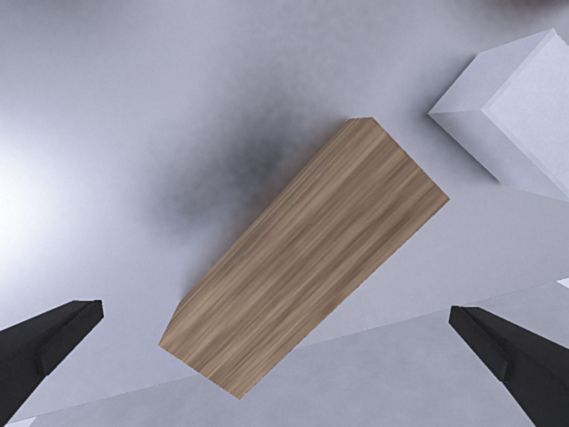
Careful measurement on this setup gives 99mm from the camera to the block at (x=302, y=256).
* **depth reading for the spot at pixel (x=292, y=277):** 101mm
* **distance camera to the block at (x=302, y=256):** 99mm
